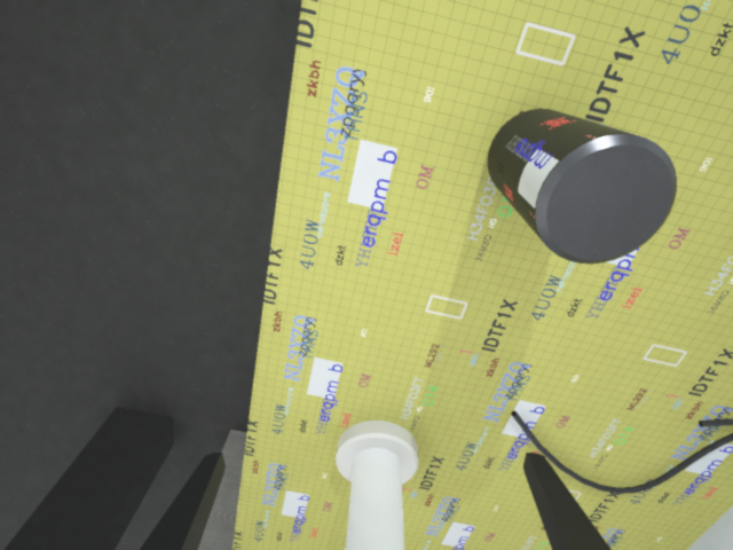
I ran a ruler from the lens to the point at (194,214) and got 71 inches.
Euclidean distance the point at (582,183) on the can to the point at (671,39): 8.9 inches
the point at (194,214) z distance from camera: 71 inches
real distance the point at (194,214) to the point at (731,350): 71.1 inches
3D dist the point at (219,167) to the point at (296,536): 55.5 inches
